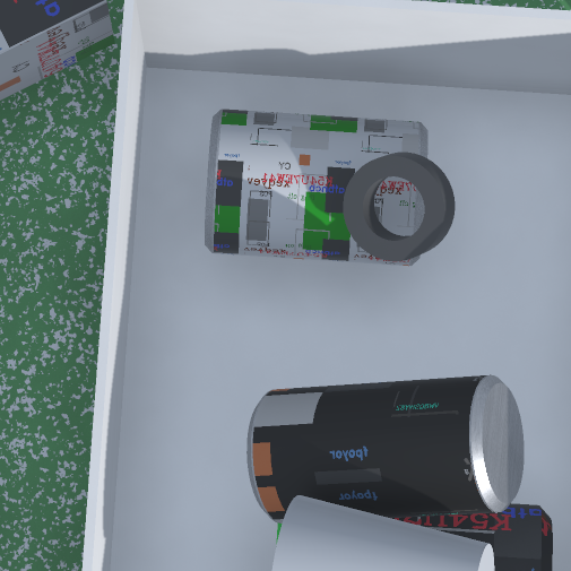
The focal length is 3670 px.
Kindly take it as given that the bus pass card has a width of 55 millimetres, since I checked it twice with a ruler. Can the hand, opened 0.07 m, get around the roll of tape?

yes

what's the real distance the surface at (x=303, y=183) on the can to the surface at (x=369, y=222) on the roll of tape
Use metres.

0.04 m

